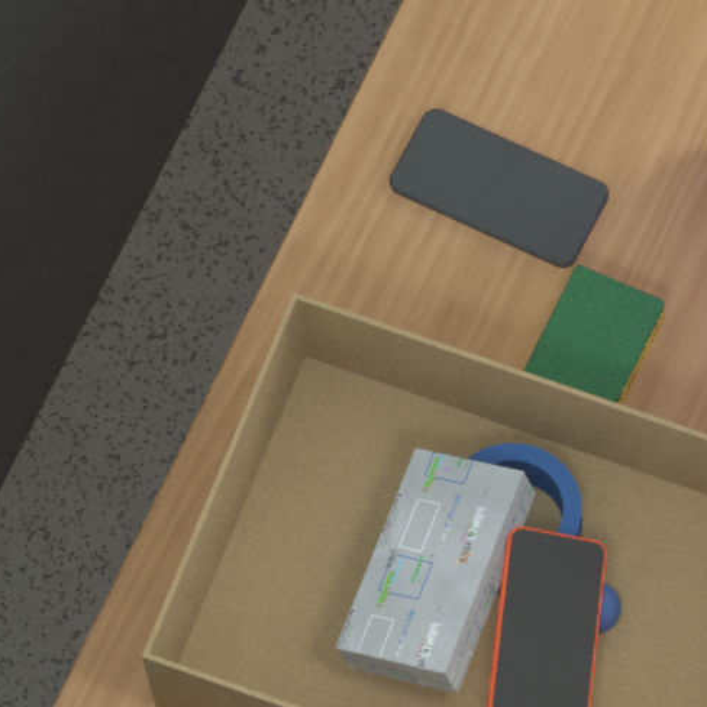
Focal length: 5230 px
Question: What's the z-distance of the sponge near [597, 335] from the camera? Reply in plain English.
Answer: The depth of the sponge near [597, 335] is 3.93 m.

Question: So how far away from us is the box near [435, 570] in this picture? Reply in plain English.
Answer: The depth at the box near [435, 570] is 3.8 m.

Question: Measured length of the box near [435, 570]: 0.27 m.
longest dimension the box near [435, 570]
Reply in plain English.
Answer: Along its longest axis, the box near [435, 570] measures 0.27 m.

